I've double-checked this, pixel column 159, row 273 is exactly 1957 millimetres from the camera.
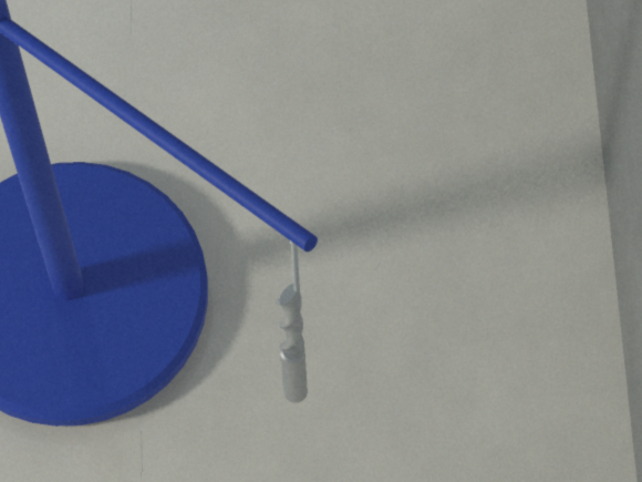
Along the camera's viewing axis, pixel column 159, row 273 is 1957 millimetres out.
